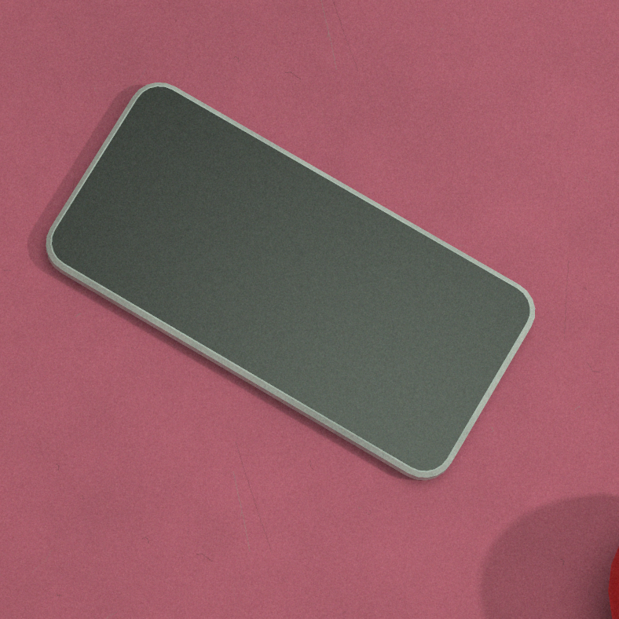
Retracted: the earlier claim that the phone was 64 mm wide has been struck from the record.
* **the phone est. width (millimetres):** 75
